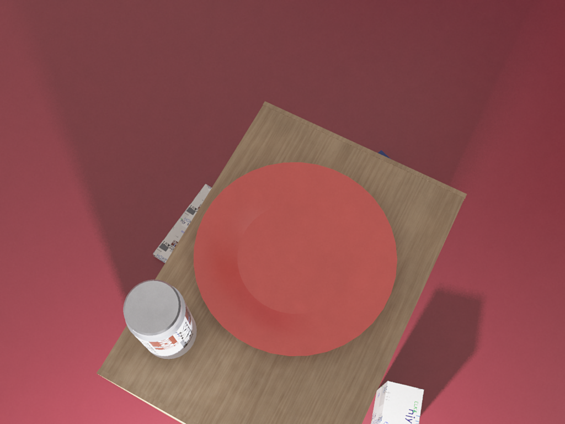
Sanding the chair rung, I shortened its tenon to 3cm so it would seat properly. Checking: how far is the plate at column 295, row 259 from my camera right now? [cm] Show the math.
Physical size: about 24.5 cm
Edge pixels: (193, 259), (396, 259)
Size in the image = 396 - 193 = 203 px
Focal length: about 660 px
Distance = focal length * physical size / size in the image = 660 * 24.5 / 203 = 79.7 cm
